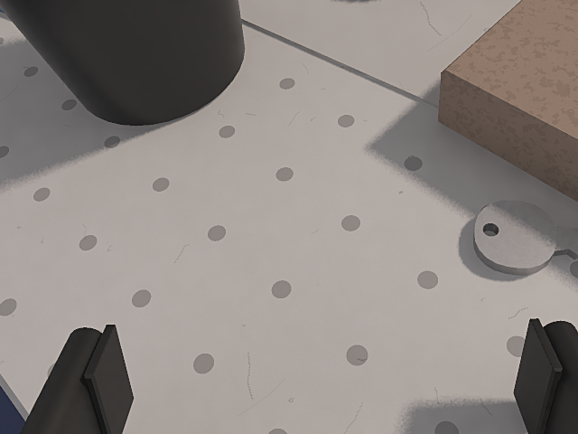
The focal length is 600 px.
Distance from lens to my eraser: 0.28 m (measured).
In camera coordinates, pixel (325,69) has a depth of 0.196 m.
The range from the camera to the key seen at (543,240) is 0.145 m.
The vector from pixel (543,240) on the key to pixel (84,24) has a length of 0.128 m.
